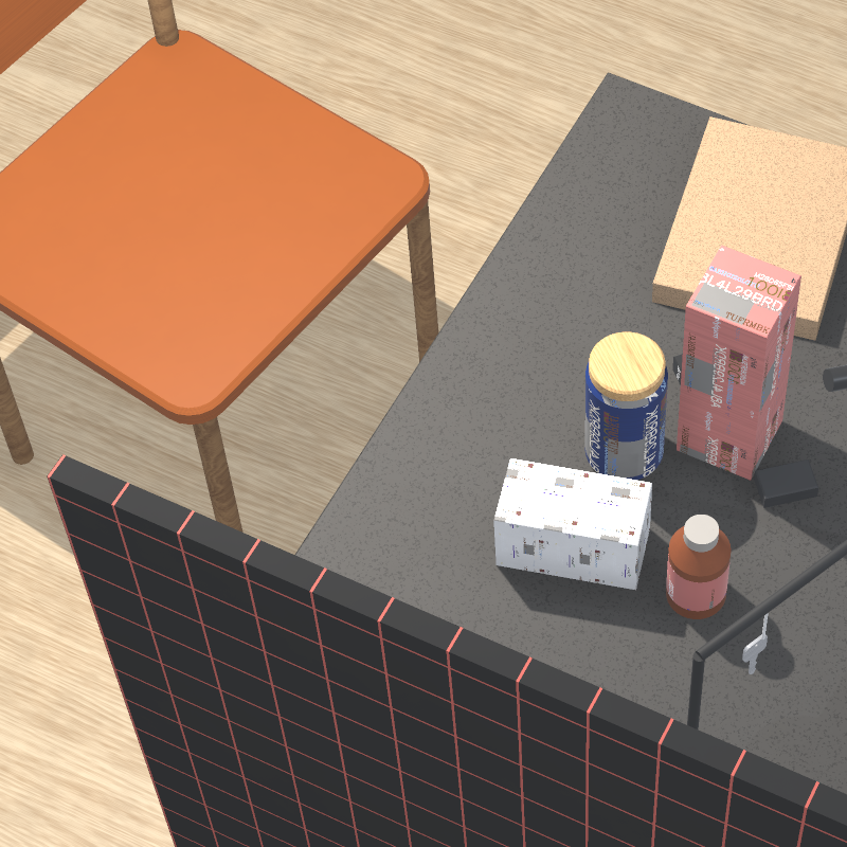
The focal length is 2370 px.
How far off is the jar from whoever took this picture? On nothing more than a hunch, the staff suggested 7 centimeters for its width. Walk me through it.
True size ≈ 7.0 cm
Opposite edges: (586, 405), (665, 405)
Apparent size = 665 - 586 = 79 px
Distance = focal length * true size / apparent size = 2370 * 7.0 / 79 = 210.0 cm
